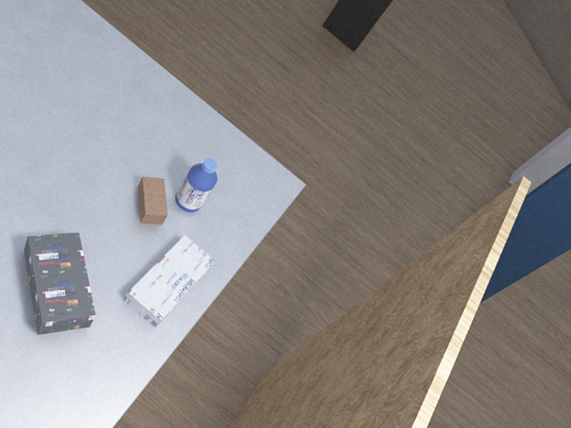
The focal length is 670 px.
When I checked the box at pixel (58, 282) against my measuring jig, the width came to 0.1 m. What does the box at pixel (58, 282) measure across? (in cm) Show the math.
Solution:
True size ≈ 10.0 cm (from the question)
There's nothing to calculate: the width is 10.0 cm.
